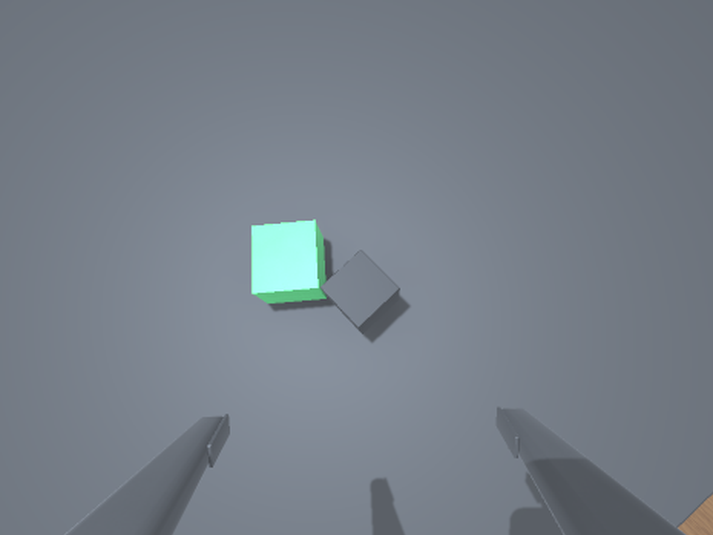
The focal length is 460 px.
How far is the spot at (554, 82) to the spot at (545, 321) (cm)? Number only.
20.8
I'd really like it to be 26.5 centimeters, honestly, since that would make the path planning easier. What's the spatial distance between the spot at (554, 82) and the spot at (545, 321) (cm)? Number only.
20.8
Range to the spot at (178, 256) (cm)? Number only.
38.2
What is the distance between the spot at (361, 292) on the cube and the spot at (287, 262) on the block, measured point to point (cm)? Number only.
5.7
